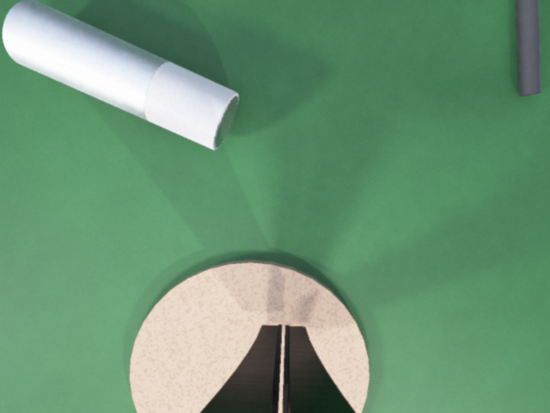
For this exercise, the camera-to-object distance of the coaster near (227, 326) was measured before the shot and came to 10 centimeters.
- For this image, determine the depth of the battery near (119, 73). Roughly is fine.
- 8 centimeters
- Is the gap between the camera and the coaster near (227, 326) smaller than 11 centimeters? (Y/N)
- Y
